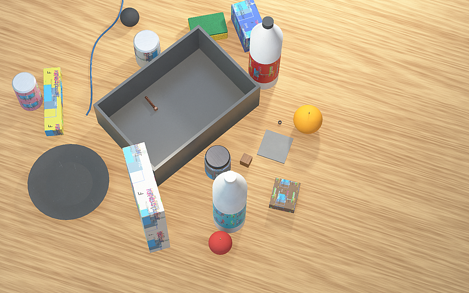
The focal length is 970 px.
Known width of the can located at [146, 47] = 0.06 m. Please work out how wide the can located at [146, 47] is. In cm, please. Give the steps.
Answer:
Real size = 6.0 cm (as stated)
Answer: 6.0 cm
